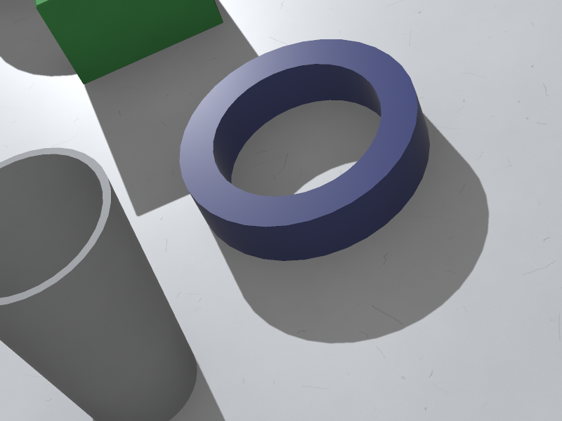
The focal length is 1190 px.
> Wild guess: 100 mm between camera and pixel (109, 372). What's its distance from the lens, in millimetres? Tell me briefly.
428 mm, roughly.
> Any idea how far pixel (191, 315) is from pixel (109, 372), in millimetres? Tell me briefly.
approx 75 mm
